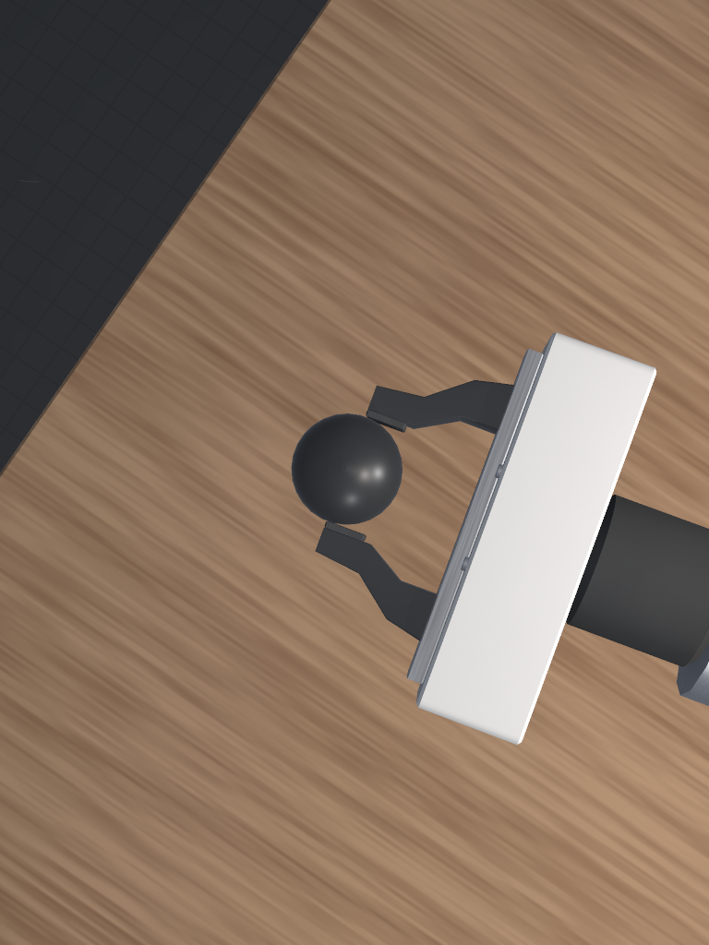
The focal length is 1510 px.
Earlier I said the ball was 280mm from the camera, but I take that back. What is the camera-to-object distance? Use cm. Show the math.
True size ≈ 3.9 cm
Edge pixels: (308, 430), (385, 507)
Size in the image = √((385 - 308)² + (507 - 430)²) = 109 px
Depth = focal length · true size / size in the image = 1510 · 3.9 / 109 = 54.0 cm
